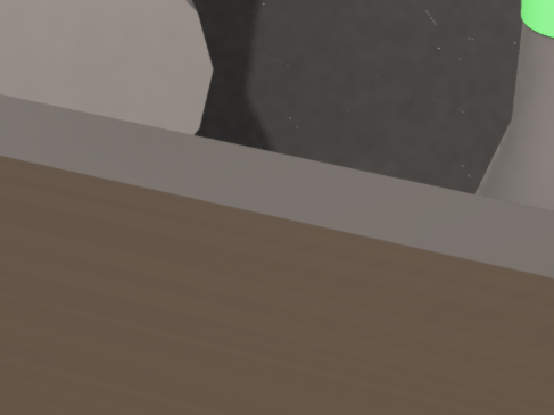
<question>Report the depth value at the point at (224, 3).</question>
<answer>898 mm.</answer>
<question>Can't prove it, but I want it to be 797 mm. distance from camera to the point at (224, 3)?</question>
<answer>898 mm.</answer>
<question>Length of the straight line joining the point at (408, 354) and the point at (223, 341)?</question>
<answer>36 mm.</answer>
